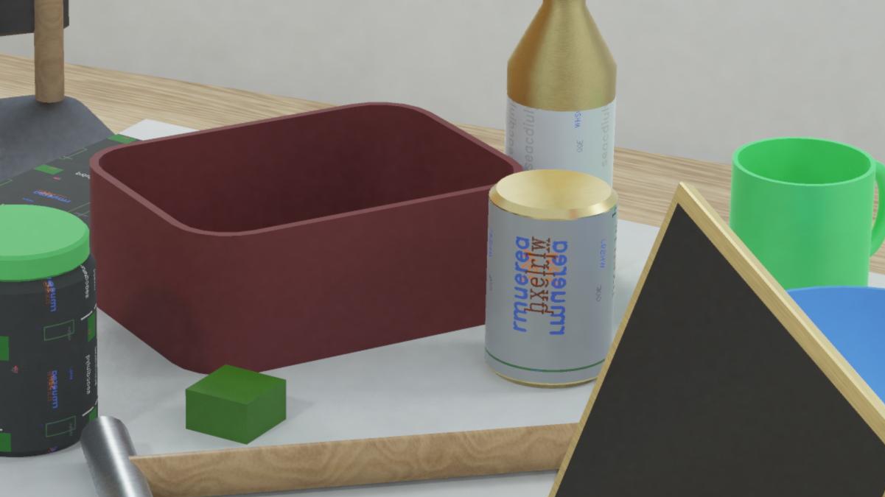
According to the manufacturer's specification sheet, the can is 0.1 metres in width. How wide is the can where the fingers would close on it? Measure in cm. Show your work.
True size ≈ 10.0 cm, as given
So the width is 10.0 cm.
